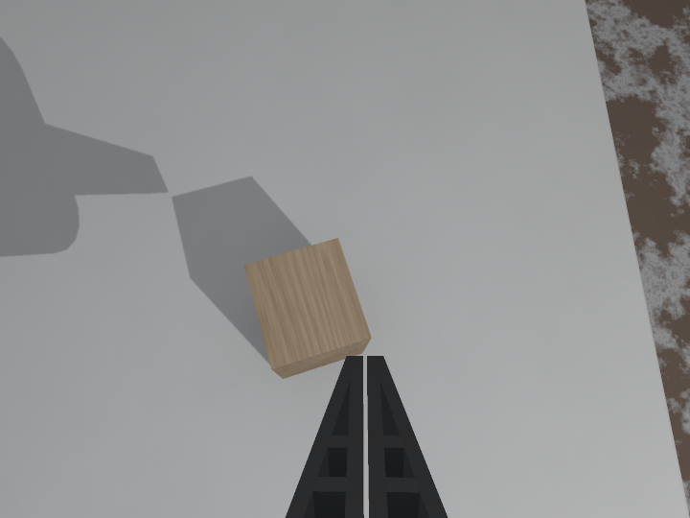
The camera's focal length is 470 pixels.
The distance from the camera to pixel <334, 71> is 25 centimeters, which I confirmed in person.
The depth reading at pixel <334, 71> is 25 centimeters.
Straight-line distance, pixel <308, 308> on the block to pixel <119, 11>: 21 centimeters.
